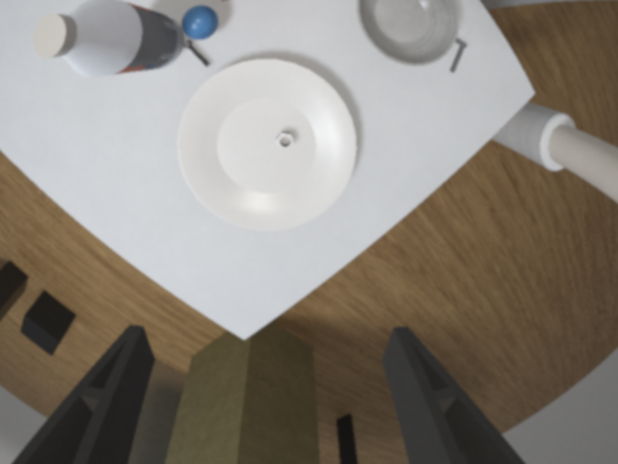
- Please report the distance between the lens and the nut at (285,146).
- 13.8 inches.
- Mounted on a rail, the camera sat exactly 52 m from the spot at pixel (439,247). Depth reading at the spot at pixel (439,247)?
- 52 m can't be right. It looks like about 52.3 inches.
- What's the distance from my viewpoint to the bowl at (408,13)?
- 11.2 inches.
